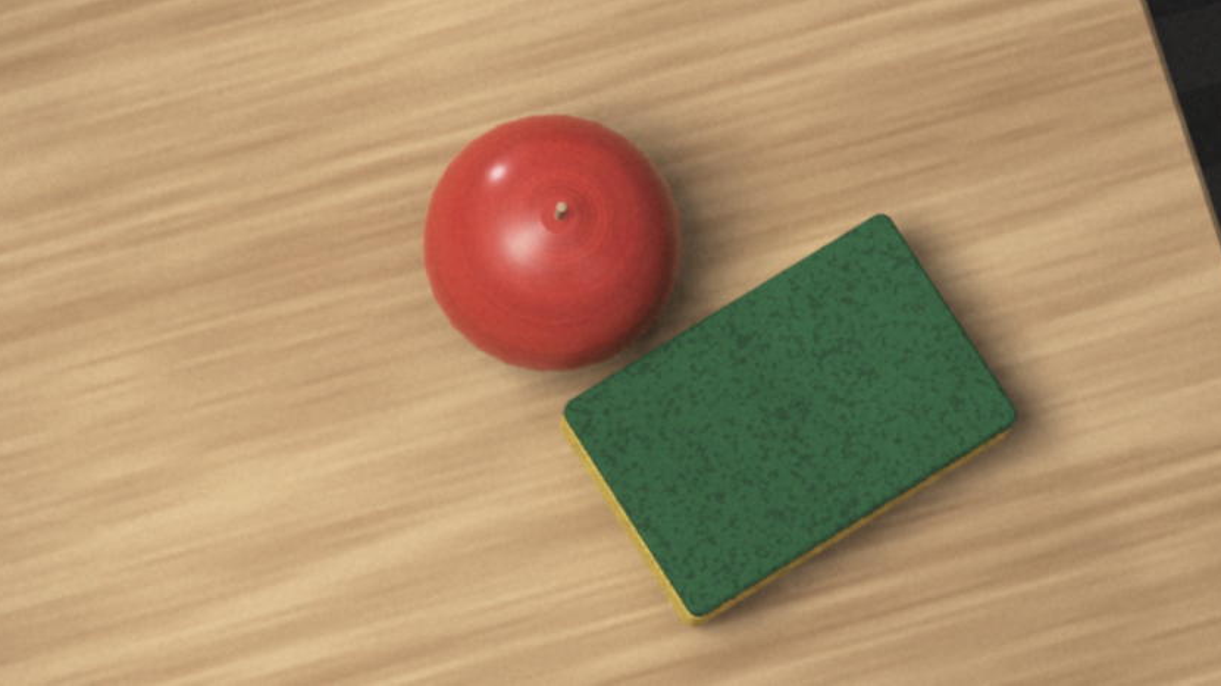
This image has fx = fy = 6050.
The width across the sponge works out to 0.07 m.
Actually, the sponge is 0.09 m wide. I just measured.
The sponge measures 0.09 m across.
